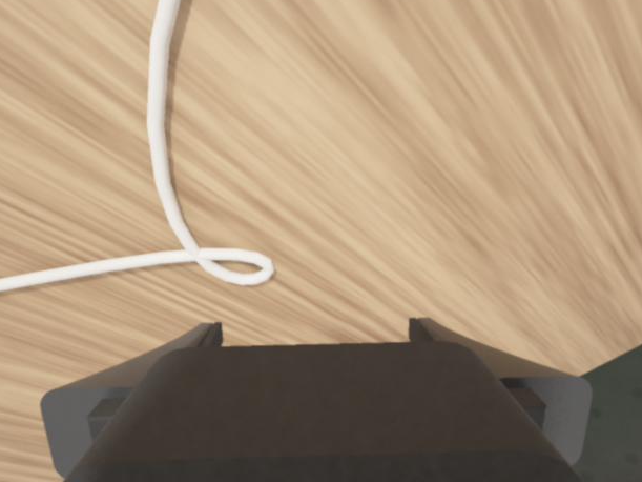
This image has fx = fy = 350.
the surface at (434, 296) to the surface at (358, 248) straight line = 6.3 centimeters
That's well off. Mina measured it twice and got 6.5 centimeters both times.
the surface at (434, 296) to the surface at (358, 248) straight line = 6.5 centimeters
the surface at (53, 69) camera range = 11.8 centimeters
